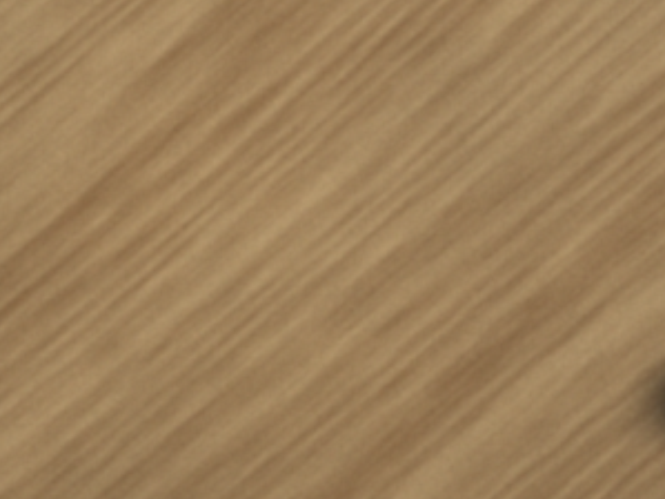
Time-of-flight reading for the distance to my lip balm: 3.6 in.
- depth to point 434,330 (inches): 5
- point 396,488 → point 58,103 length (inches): 3
